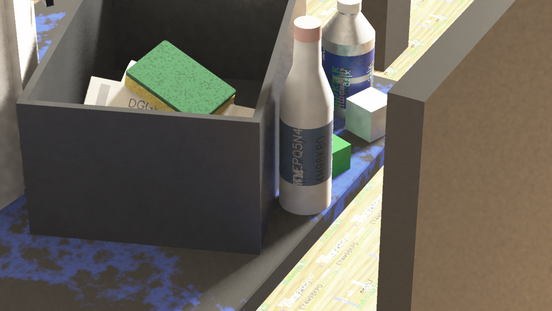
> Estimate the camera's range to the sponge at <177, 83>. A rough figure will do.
The depth is 65 inches.
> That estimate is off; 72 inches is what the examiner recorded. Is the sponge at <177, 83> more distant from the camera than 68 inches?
Yep.
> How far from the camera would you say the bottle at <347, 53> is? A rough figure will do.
The camera is 78 inches from the bottle at <347, 53>.
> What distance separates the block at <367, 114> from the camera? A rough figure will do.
That's 78 inches.
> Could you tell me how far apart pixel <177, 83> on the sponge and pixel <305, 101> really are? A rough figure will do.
It comes to 7 inches.
